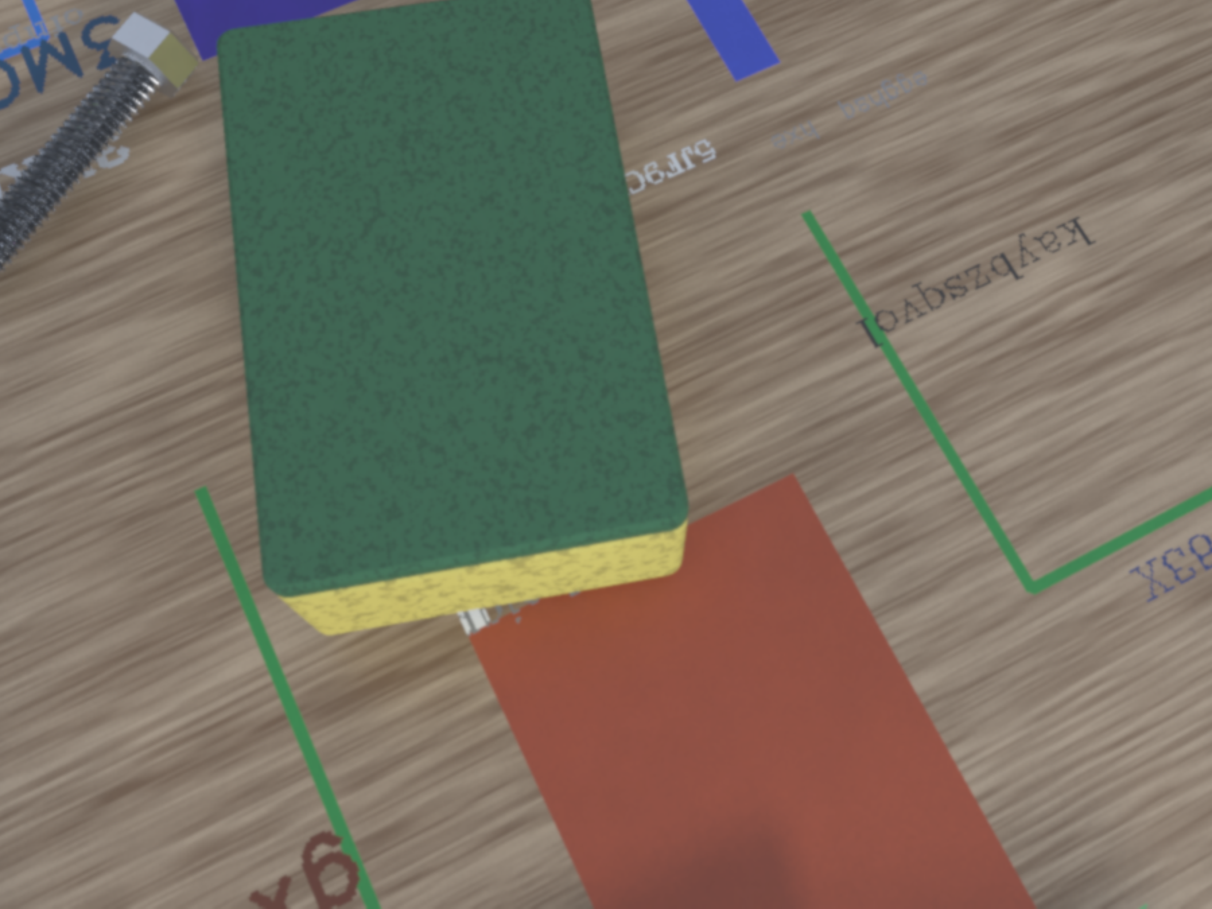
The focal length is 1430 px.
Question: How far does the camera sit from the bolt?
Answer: 28.3 centimeters

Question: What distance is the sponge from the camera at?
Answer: 24.2 centimeters

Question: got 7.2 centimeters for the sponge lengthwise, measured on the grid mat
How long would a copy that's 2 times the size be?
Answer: 14.4 centimeters

